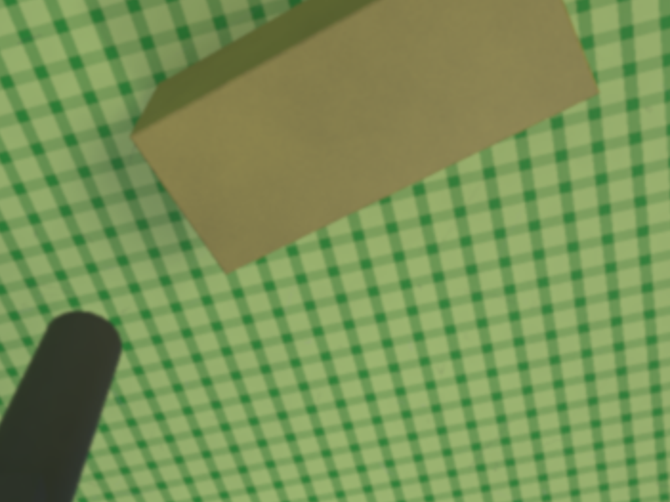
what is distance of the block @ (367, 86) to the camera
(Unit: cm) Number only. 16.8
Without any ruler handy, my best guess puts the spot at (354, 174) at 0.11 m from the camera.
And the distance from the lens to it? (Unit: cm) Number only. 17.8
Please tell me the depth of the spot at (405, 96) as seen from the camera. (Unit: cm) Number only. 16.9
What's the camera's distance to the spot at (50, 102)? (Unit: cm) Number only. 20.8
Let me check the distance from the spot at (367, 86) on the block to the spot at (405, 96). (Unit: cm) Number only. 0.9
